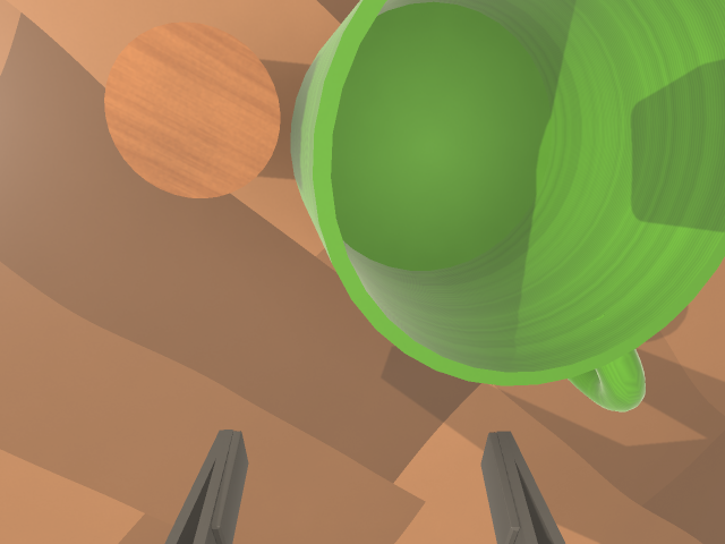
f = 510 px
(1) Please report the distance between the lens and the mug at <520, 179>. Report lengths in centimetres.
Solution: 16.5 centimeters, roughly.
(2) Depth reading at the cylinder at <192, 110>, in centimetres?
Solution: Somewhere near 9.9 centimeters.
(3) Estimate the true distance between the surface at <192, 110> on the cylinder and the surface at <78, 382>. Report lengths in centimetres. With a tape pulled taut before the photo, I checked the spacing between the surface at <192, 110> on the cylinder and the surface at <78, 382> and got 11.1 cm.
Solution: I get 11.1 centimeters.
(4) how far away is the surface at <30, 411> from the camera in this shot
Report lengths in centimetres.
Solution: That's 16.6 centimeters.
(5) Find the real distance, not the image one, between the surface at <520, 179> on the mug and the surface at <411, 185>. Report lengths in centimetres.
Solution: I get 3.8 centimeters.
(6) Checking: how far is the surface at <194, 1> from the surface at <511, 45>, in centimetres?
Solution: Straight line: 9.4 centimeters.
